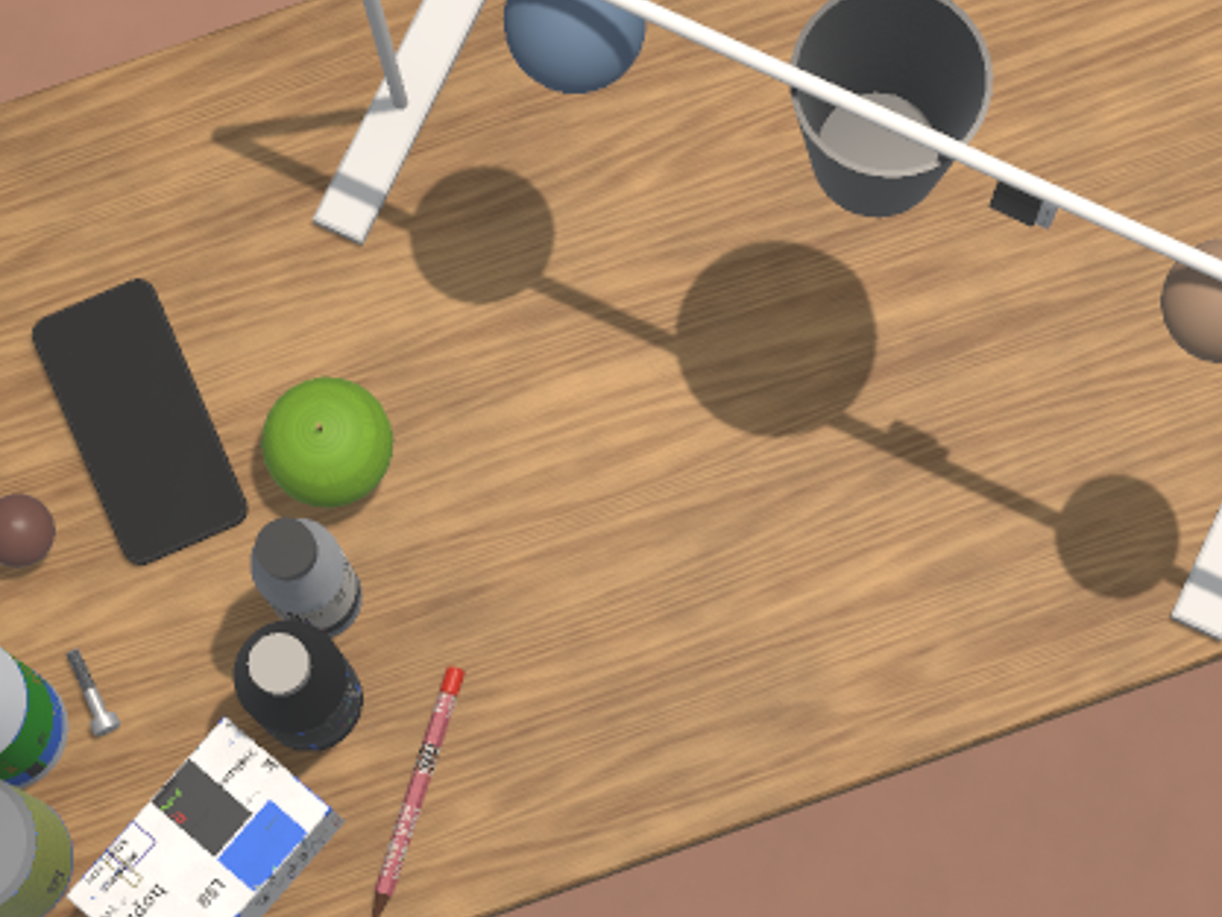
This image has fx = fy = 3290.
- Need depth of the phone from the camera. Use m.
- Estimated at 1.79 m.
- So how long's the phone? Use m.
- 0.15 m.
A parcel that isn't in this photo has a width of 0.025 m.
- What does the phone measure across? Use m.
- My estimate is 0.07 m.
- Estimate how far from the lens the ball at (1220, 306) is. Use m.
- That's 1.46 m.
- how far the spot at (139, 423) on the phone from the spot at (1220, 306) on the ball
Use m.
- Straight line: 0.63 m.
